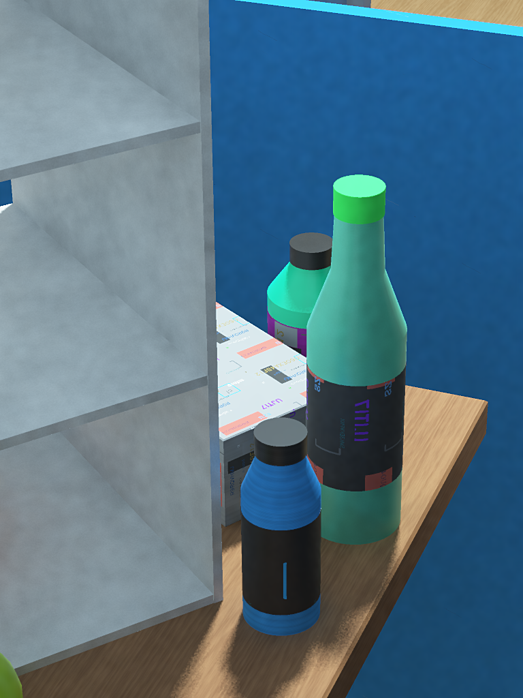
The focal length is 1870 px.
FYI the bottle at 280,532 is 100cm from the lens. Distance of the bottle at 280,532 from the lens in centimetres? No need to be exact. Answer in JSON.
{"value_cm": 100}
